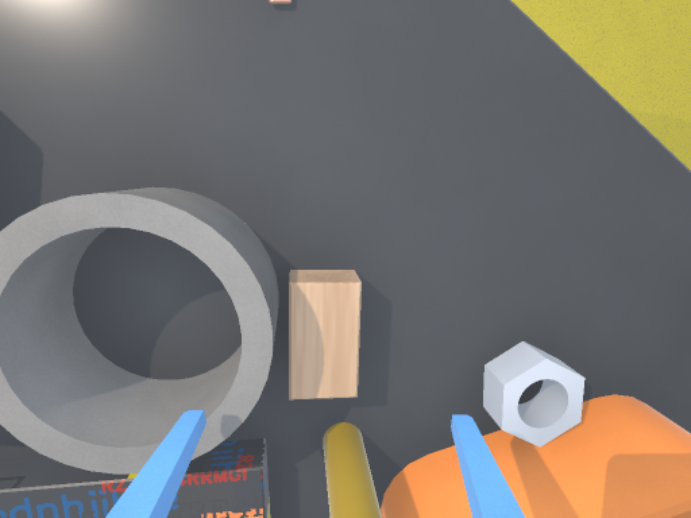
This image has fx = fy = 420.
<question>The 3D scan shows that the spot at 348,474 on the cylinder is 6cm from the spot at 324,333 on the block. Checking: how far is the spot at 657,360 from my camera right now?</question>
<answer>The camera sees the spot at 657,360 at a depth of 23cm.</answer>
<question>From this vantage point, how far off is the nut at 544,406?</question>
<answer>The distance between the lens and the nut at 544,406 is 22cm.</answer>
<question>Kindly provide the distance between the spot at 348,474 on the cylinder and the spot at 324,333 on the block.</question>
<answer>The 3D distance between the spot at 348,474 on the cylinder and the spot at 324,333 on the block comes to 6cm.</answer>
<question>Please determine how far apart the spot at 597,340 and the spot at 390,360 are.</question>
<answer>From the spot at 597,340 to the spot at 390,360 it is 11cm.</answer>
